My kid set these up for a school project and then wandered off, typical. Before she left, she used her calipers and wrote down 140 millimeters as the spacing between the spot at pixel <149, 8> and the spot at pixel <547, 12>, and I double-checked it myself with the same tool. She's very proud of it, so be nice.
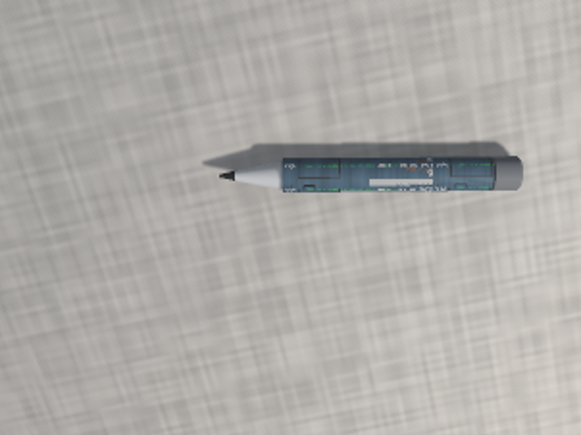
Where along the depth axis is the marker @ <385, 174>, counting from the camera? 266 millimeters.
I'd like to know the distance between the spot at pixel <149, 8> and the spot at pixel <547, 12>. 140 millimeters.
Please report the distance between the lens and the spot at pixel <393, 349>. 299 millimeters.
